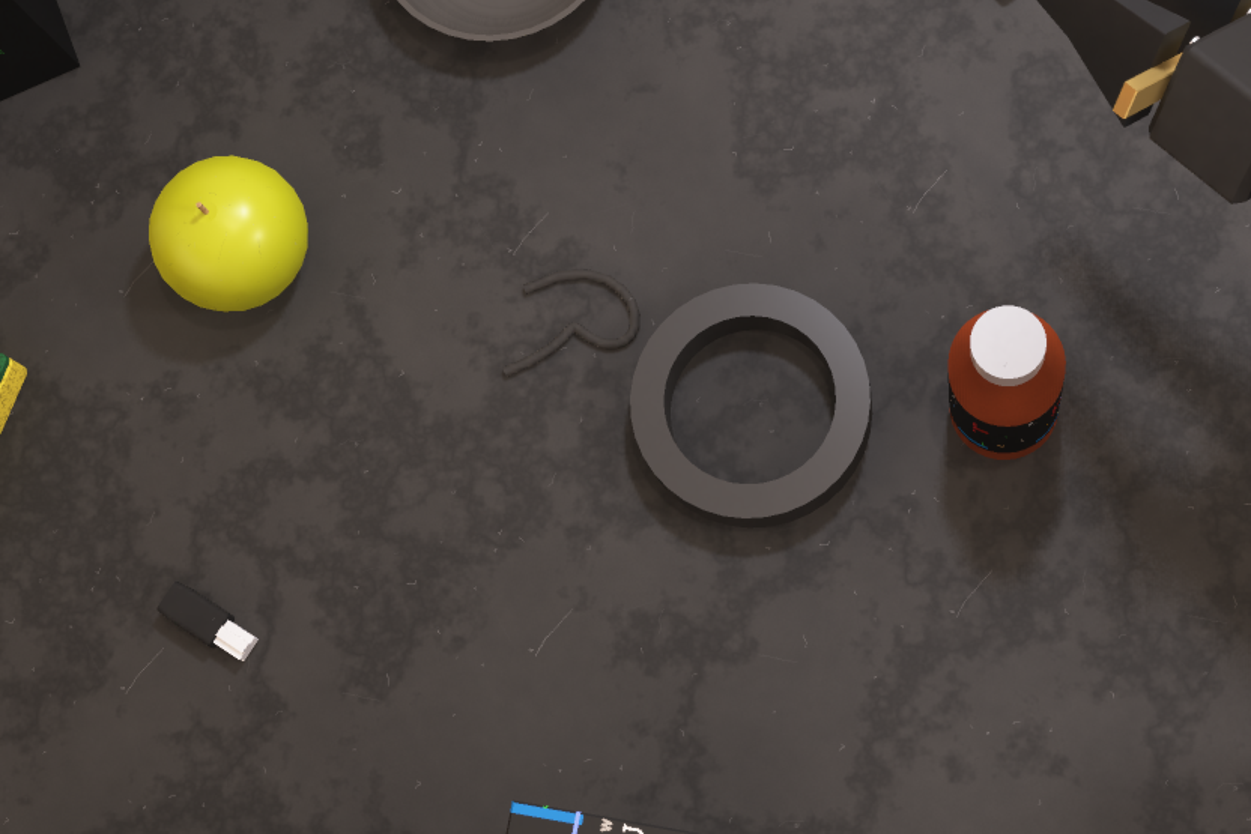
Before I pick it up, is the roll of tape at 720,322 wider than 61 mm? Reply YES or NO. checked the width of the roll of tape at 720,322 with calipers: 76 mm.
YES
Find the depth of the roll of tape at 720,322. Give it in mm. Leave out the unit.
726
